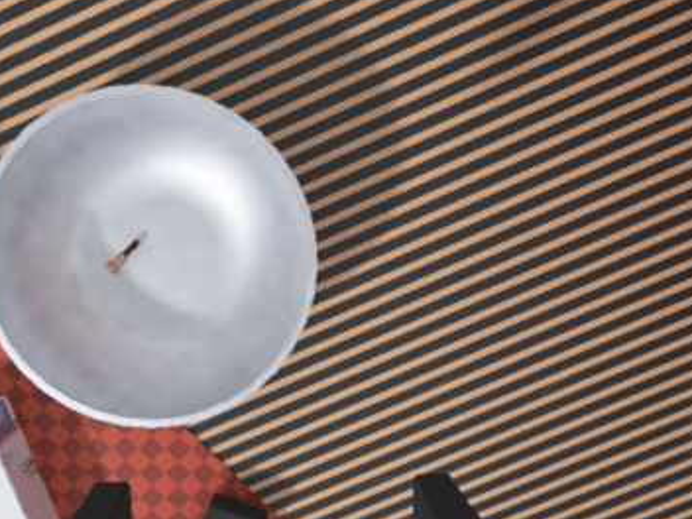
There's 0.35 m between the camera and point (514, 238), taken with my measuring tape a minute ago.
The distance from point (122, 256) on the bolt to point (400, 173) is 0.156 m.
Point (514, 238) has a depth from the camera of 0.35 m.
